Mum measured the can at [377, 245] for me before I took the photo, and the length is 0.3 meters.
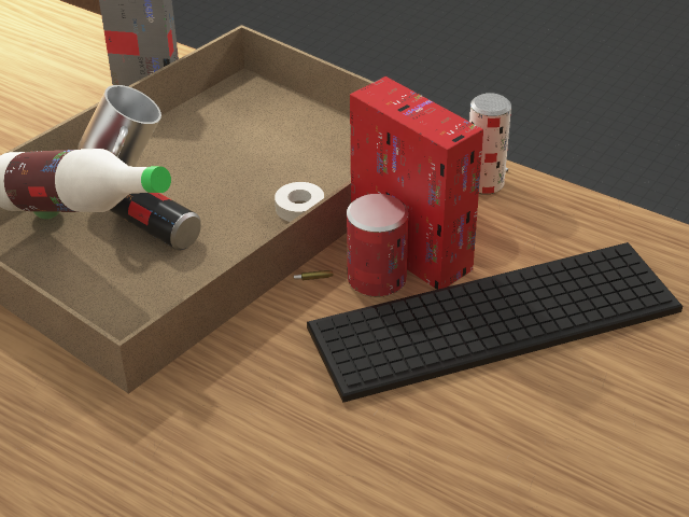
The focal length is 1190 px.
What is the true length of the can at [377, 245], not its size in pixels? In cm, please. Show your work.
Physical size = 30.0 cm (as stated)
Answer: 30.0 cm
